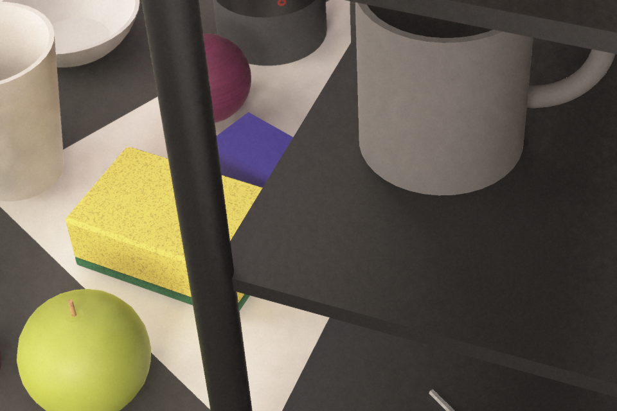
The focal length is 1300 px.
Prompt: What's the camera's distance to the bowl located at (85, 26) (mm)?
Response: 907mm

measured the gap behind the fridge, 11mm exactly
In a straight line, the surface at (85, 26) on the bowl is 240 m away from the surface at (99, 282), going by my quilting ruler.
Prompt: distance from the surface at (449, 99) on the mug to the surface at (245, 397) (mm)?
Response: 163mm

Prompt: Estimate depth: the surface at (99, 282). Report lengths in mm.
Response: 739mm

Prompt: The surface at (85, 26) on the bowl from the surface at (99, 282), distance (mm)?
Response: That 240 m doesn't fit this picture. I'd estimate 241mm.

